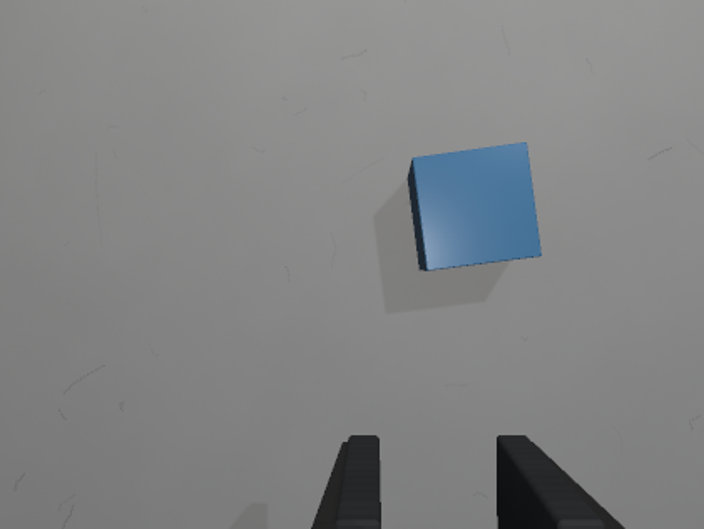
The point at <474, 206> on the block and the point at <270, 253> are 9cm apart.
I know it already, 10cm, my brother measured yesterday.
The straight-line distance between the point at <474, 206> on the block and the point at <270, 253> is 10cm.
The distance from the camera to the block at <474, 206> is 18cm.
